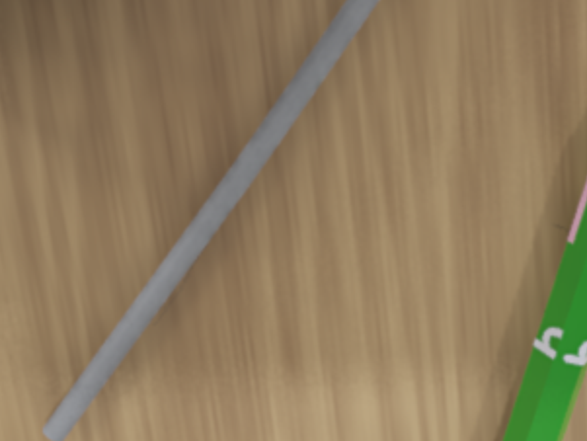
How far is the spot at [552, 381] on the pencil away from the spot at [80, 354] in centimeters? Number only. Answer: 7.5
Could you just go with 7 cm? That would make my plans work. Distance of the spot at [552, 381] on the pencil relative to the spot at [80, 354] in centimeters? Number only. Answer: 7.5
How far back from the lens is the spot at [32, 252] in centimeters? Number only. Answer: 18.3
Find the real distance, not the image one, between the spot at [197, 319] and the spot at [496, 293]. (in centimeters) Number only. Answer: 4.8
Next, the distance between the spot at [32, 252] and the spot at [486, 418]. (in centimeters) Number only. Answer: 7.8
